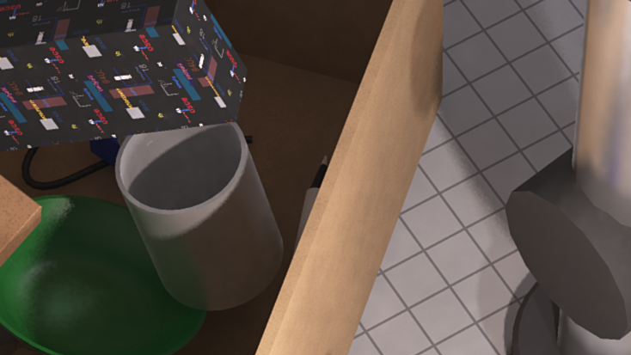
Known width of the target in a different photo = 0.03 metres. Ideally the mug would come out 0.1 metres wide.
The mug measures 0.08 metres across.
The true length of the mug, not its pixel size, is 0.12 metres.
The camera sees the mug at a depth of 1.66 metres.
